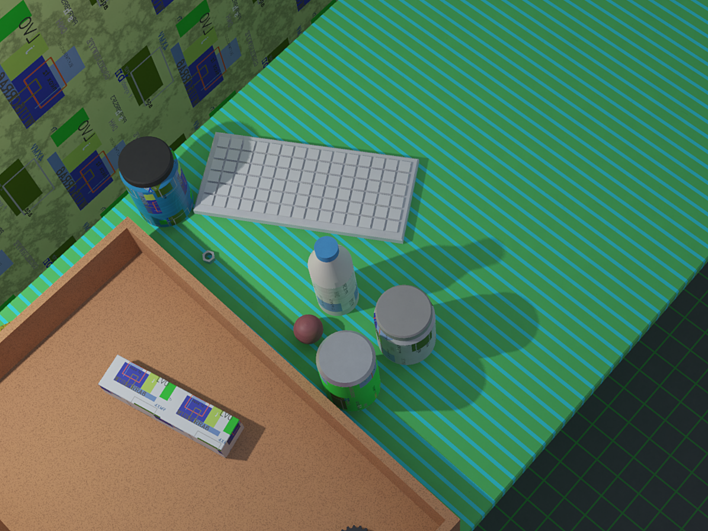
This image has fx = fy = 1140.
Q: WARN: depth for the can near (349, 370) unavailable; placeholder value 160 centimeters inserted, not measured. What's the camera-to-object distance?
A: About 139 centimeters.
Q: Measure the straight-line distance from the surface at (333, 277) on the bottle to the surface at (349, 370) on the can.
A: About 12 centimeters.
